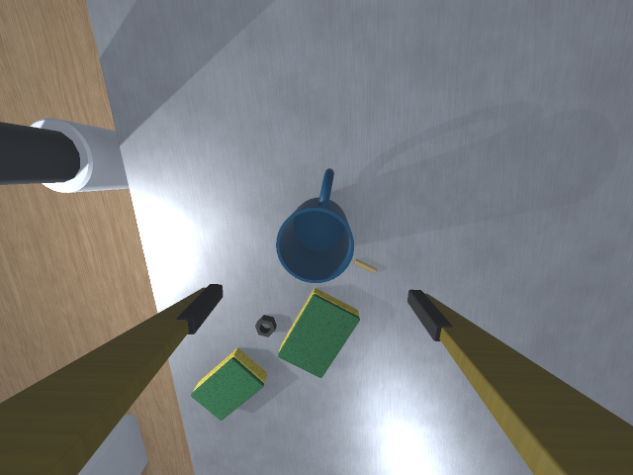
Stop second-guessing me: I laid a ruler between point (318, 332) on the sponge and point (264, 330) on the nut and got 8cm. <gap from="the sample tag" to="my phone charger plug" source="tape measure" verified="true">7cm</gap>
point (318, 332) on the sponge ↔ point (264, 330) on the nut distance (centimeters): 8
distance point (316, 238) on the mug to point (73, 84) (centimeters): 115
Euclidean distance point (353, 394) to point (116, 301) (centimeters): 115
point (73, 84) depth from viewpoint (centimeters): 90
